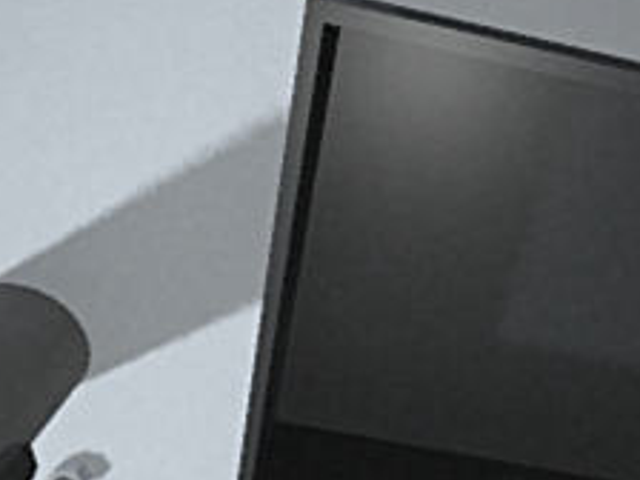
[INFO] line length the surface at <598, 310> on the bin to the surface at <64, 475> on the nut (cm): 21.1
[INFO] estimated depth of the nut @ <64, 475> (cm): 25.2
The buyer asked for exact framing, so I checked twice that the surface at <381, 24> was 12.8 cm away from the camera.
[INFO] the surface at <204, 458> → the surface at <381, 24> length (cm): 18.6
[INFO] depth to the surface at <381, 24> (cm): 12.8
